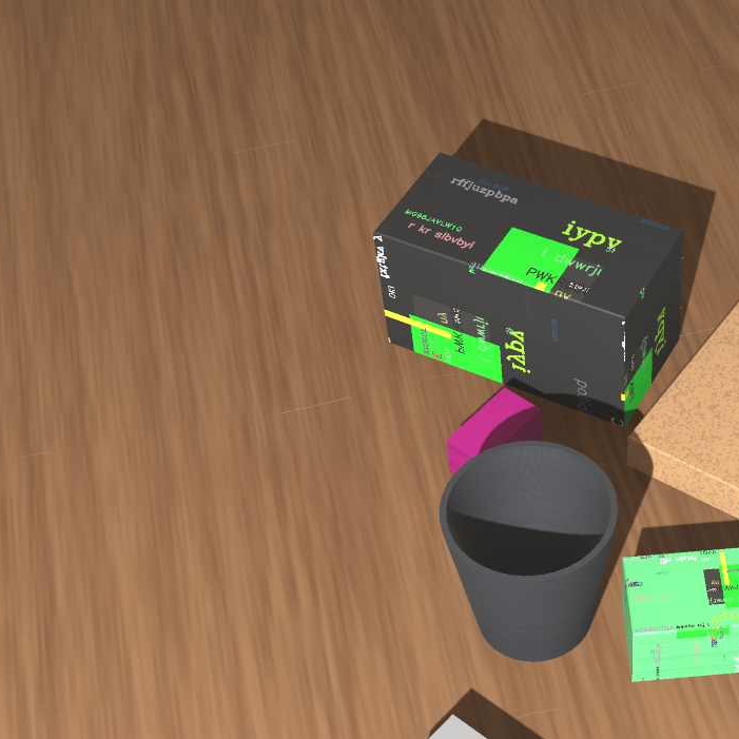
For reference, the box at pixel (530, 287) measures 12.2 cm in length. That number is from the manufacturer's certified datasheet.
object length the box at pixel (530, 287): 12.2 cm
